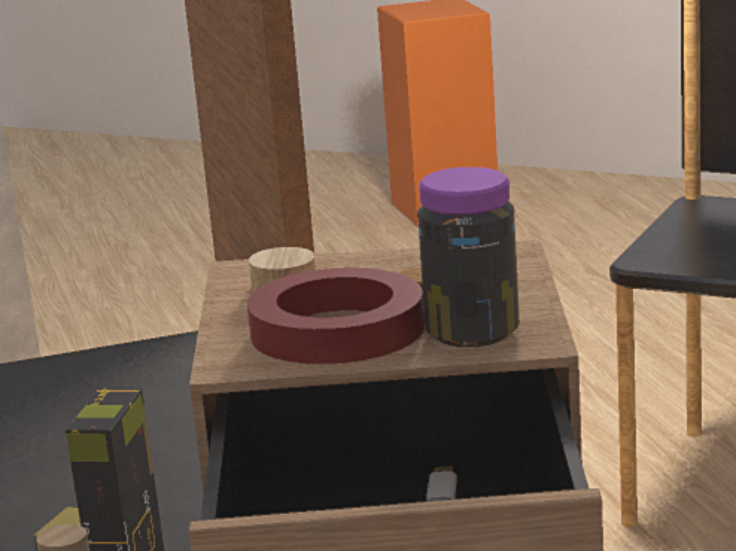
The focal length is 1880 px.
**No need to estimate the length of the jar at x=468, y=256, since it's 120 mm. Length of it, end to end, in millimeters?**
120 mm

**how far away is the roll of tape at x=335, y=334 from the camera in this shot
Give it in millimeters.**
1249 mm

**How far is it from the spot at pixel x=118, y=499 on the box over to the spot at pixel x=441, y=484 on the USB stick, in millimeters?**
547 mm

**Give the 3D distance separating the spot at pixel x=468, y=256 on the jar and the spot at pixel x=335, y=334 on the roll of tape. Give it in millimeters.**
102 mm

